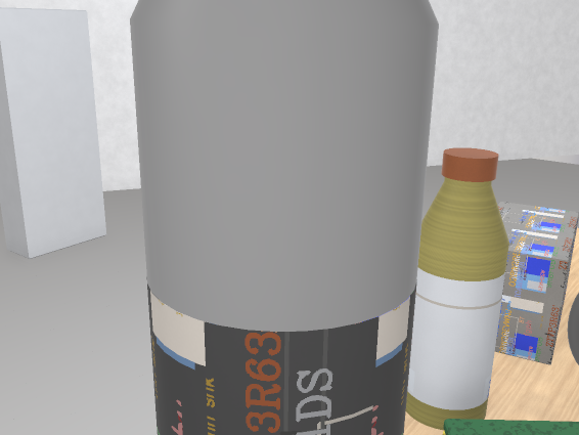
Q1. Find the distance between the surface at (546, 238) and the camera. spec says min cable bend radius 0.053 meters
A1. roughly 0.449 meters

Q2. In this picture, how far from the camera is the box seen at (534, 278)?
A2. roughly 0.421 meters

